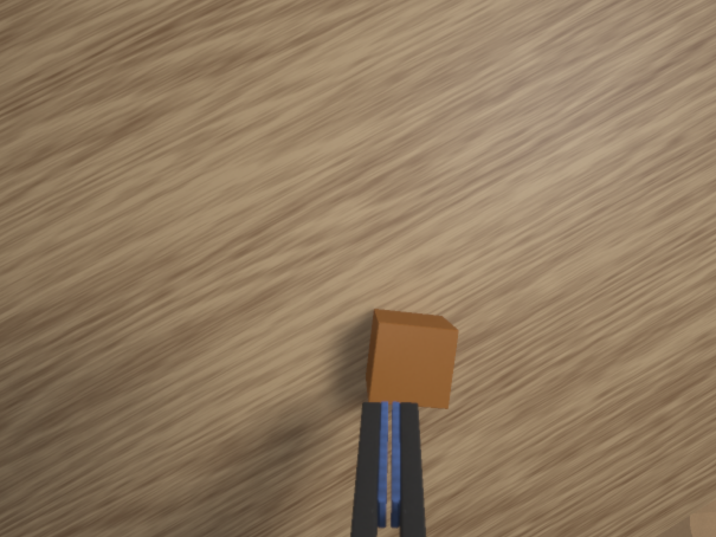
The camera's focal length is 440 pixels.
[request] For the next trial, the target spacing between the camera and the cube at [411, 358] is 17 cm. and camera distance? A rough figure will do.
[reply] 14 cm
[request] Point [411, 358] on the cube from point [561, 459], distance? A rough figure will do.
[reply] 9 cm
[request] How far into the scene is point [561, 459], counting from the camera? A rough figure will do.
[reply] 17 cm
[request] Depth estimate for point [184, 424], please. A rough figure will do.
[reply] 17 cm
